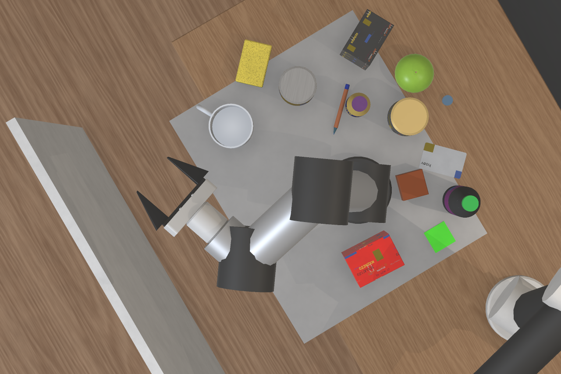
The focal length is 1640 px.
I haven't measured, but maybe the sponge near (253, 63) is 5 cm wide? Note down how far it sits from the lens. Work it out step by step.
Physical size ~ 5.5 cm
Opposite edges: (240, 60), (267, 66)
Size in pixels = sqrt((267 - 240)**2 + (66 - 60)**2) = 28 px
Distance = focal length * physical size / size in pixels = 1640 * 5.5 / 28 = 322.1 cm
